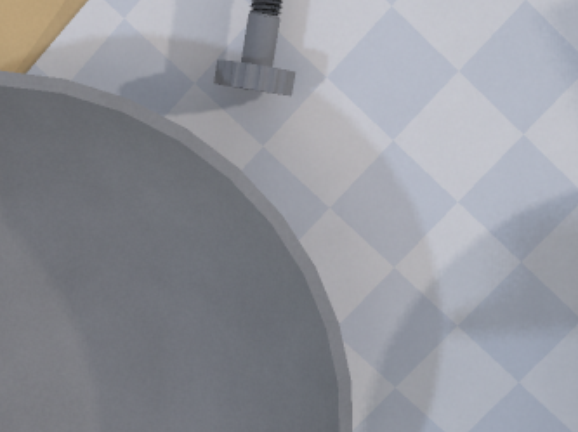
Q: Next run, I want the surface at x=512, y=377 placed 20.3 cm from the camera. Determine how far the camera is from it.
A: 22.5 cm
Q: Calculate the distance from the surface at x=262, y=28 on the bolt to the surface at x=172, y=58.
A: 2.7 cm
